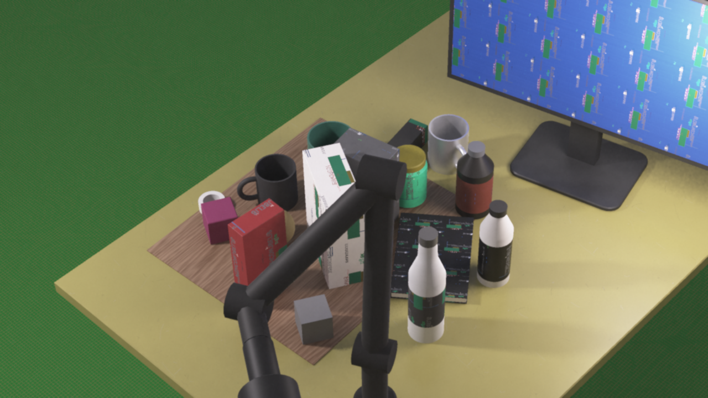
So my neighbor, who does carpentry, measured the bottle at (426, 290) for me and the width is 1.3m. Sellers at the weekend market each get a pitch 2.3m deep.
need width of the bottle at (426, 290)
About 0.06m, going by the photo. Is 1.3m a typo?

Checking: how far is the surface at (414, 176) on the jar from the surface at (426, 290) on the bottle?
Just about 0.31m.

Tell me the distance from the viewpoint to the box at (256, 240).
Its depth is about 2.24m.

